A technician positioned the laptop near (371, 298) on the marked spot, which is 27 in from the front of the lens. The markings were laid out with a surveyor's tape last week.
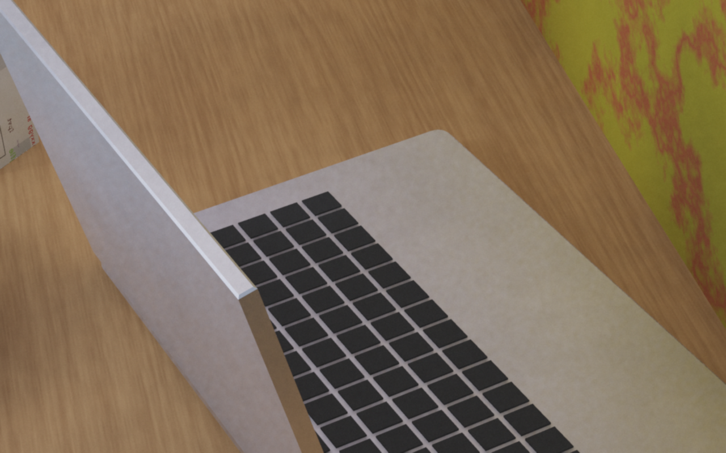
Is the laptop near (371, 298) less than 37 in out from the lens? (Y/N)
Y
